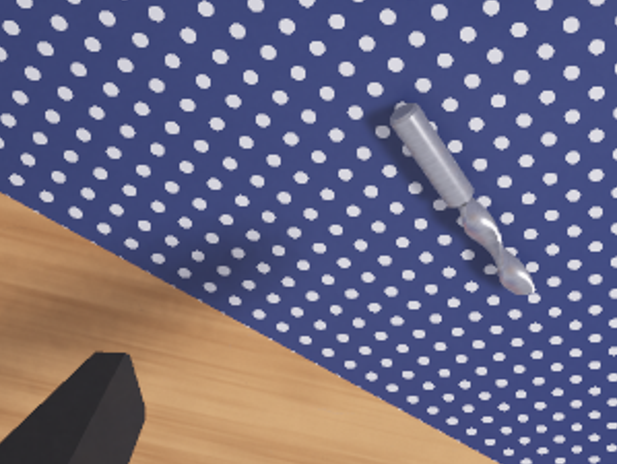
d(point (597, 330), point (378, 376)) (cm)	7.9
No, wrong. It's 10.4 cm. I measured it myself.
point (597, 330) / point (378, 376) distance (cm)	10.4
